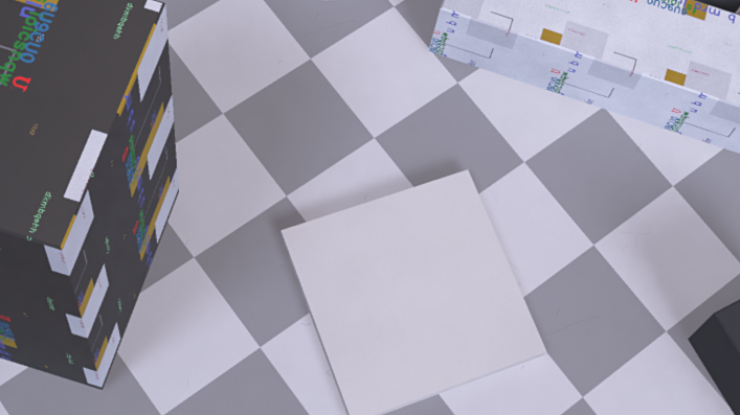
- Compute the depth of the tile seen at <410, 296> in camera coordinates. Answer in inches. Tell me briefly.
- About 24.8 inches.
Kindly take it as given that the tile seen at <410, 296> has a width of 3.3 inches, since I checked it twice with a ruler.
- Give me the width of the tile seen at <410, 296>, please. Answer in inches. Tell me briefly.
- Using the given value, 3.3 inches.
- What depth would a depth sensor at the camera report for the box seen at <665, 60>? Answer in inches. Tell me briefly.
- Depth: 24.4 inches.
